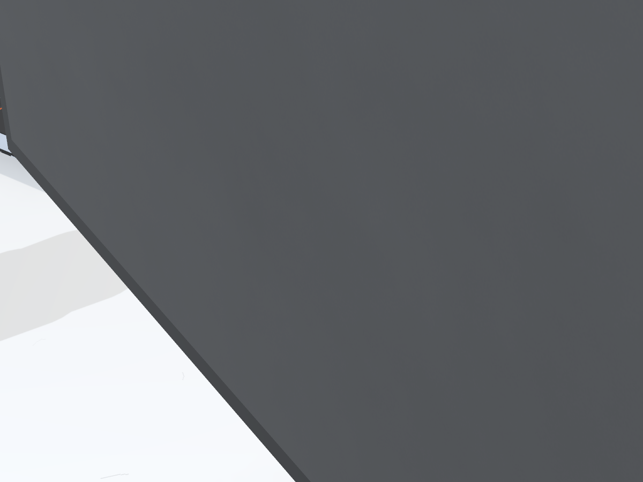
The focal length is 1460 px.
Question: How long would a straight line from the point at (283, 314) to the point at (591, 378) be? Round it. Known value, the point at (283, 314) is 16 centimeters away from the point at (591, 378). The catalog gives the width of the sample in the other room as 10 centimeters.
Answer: 16 centimeters

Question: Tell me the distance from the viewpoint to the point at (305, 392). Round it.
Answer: 49 centimeters

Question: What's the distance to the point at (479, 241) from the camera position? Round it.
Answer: 37 centimeters

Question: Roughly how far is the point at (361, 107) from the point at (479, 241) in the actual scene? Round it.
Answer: 5 centimeters

